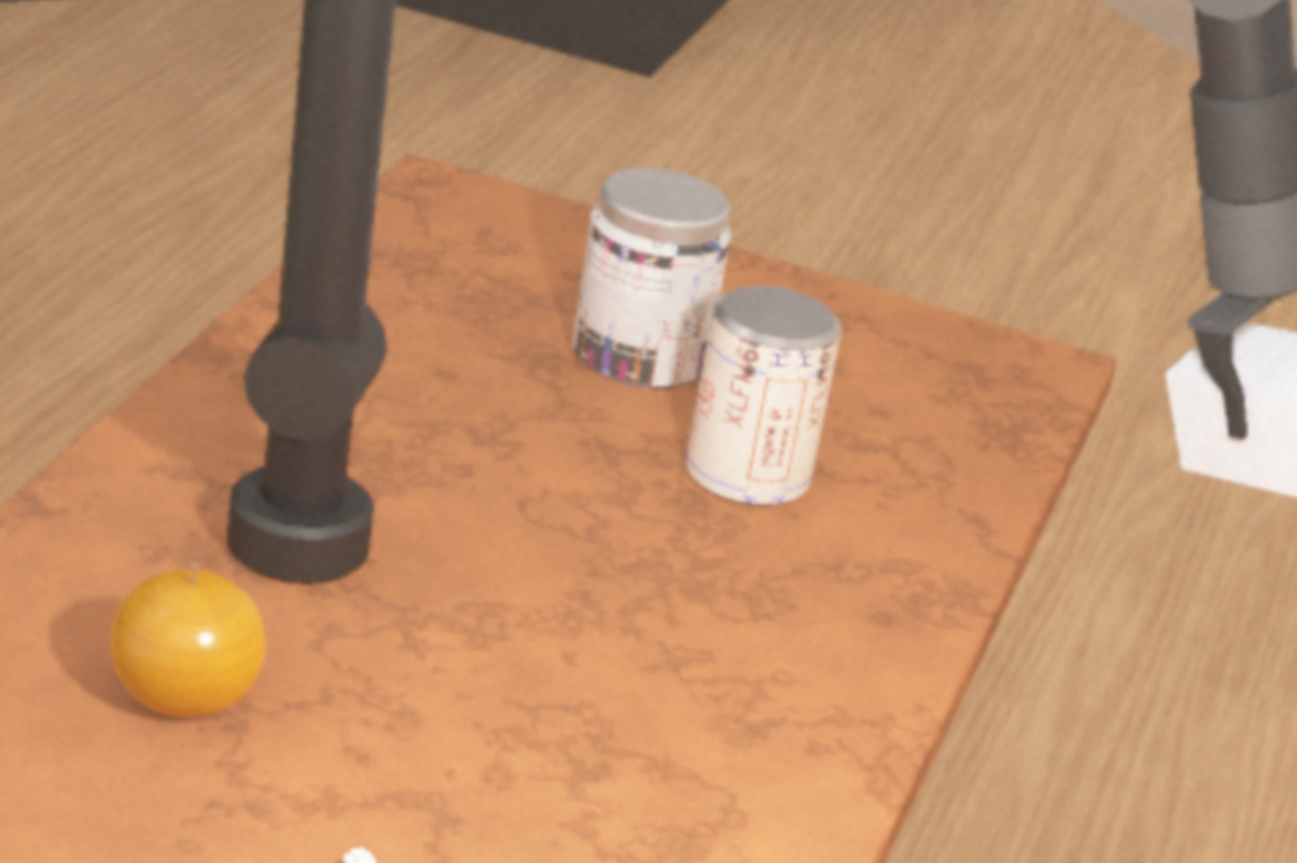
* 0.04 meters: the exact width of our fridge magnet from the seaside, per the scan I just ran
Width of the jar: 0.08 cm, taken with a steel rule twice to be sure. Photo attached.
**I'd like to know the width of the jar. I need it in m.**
About 0.08 meters, going by the photo. Is 0.08 cm a typo?

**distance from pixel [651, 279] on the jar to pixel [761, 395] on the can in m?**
0.14 meters

